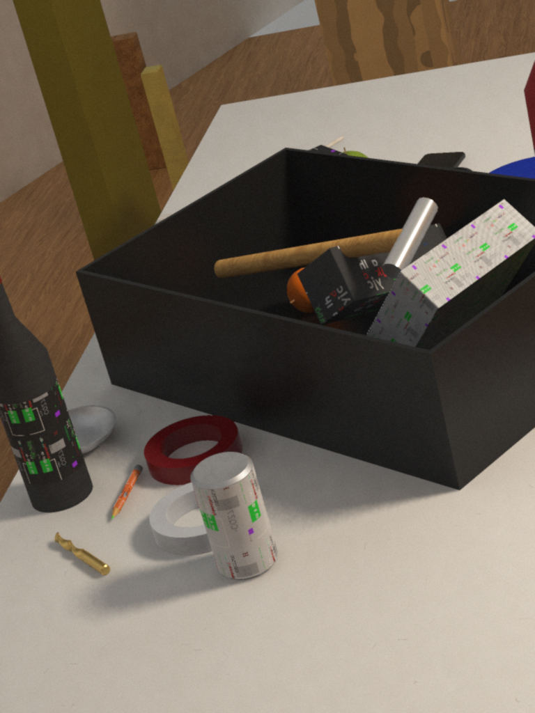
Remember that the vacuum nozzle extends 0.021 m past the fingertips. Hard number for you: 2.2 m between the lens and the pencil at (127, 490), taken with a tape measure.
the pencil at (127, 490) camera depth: 2.2 m
